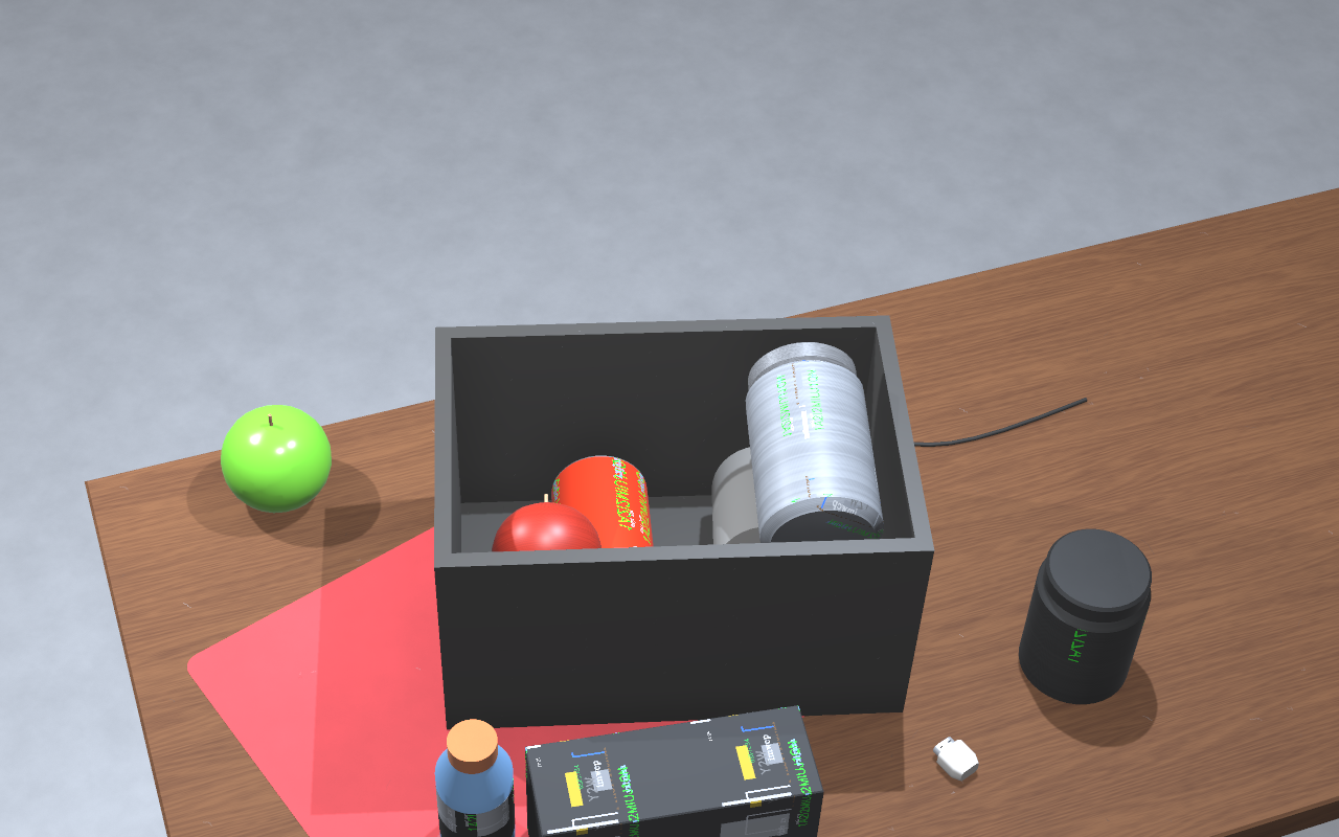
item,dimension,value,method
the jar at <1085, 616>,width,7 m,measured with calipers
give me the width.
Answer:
It looks closer to 7 cm, so I'd double-check that 7 m.
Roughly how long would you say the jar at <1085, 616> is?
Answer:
Around 12 cm.
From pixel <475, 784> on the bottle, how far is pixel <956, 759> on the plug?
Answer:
Around 32 cm.
